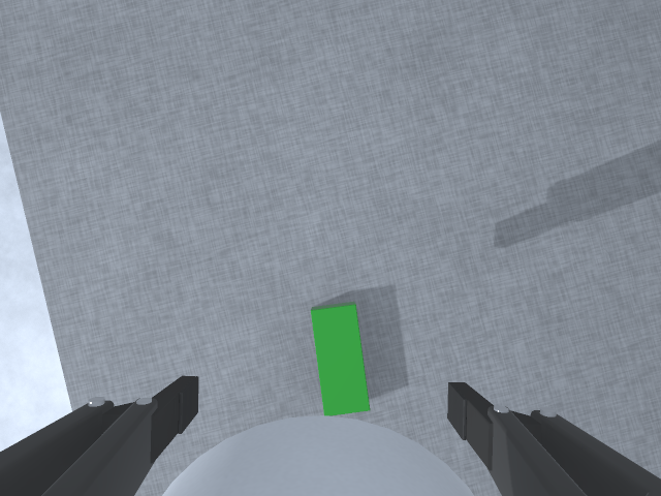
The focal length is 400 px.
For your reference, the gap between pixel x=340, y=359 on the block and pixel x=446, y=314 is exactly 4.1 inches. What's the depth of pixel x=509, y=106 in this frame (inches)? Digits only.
14.4
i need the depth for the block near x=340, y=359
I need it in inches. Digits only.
13.1
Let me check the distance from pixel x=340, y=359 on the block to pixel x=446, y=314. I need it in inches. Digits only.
4.1
